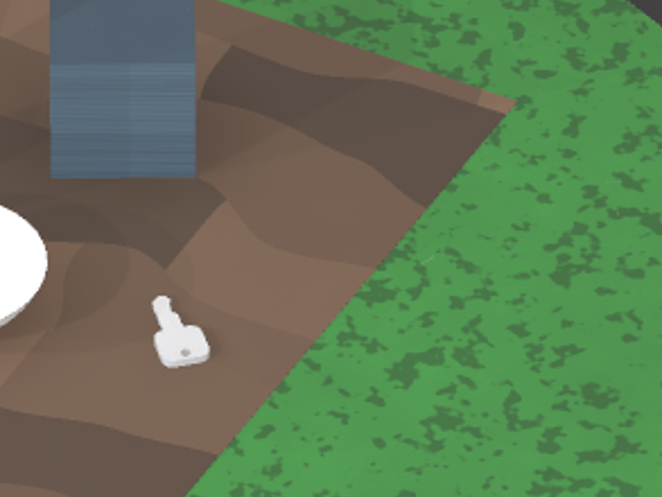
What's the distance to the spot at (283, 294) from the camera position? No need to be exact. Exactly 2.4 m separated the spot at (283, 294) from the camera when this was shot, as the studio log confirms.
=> It's 2.4 m away.
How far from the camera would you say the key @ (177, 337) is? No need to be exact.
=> That's 2.4 m.
